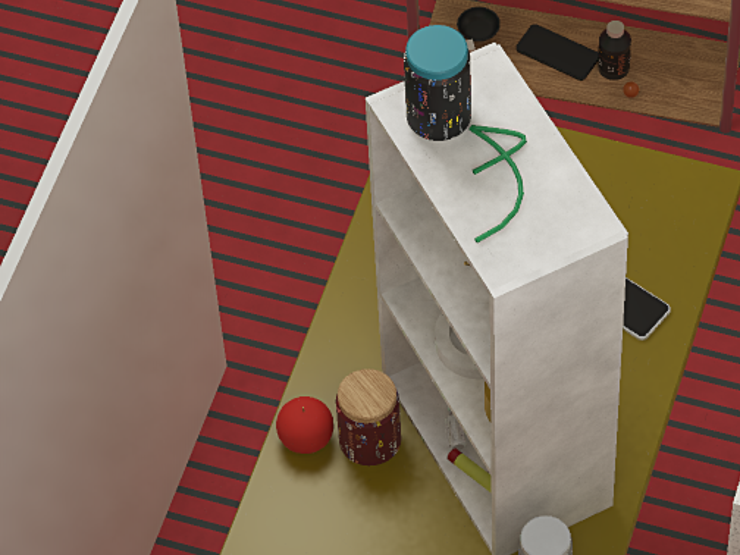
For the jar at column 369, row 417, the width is 0.08 metres.
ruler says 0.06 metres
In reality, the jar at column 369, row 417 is 0.06 metres wide.
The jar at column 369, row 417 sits 3.09 metres from the camera.
